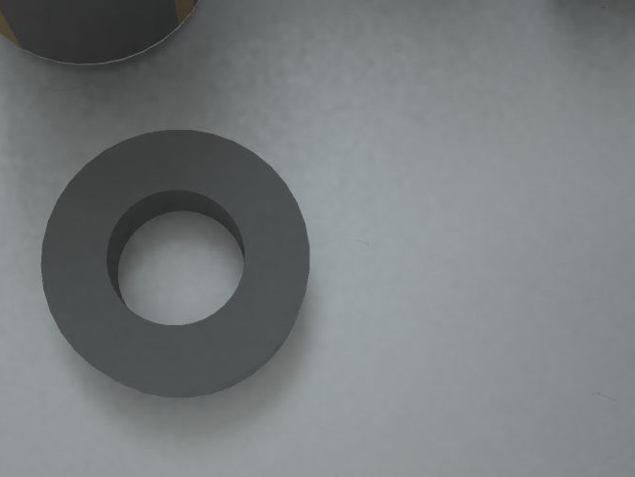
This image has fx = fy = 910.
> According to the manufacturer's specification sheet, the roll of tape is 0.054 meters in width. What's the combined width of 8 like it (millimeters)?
432 mm
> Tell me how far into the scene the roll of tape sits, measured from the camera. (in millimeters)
Approximately 187 mm
